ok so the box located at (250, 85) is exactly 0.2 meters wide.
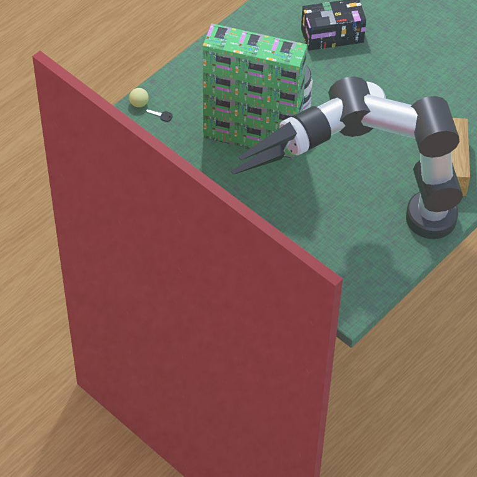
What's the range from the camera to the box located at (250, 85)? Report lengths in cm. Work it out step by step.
Real size = 20.0 cm (given)
Edges: (203, 80), (303, 101)
Size in the image = √((303 - 203)² + (101 - 80)²) = 102 px
Focal length ≈ 1590 px
Distance from the camera = focal length · real size / size in the image = 1590 · 20.0 / 102 = 311.8 cm
